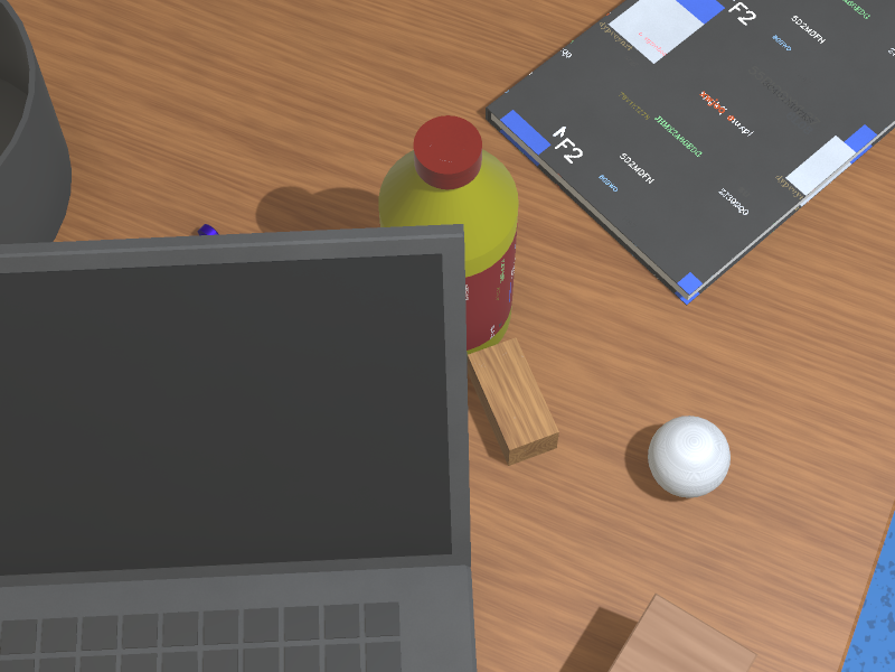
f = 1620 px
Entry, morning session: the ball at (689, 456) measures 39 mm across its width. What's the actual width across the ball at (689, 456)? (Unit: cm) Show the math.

Actual size = 3.9 cm (given)
There's nothing to calculate: the width is 3.9 cm.
